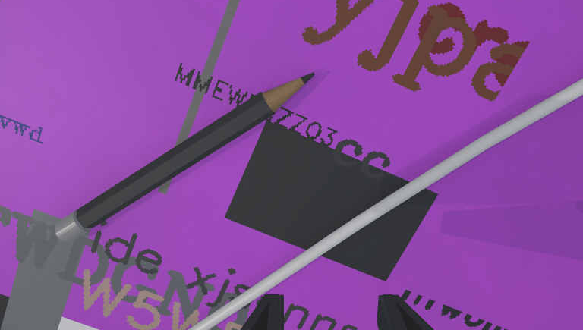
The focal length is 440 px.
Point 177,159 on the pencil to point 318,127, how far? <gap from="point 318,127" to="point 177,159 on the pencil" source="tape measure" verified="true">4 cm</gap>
4 cm
